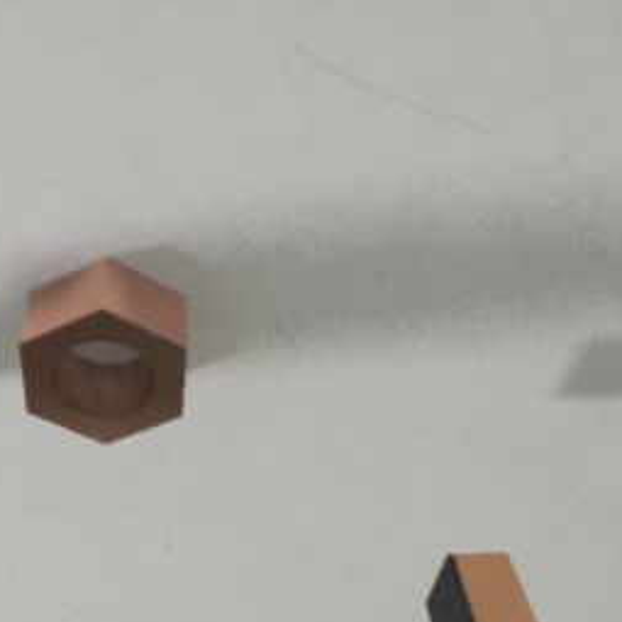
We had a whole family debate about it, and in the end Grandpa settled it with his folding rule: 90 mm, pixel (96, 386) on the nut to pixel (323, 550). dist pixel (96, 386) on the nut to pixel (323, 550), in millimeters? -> 90
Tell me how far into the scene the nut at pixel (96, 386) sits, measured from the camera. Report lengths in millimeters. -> 165
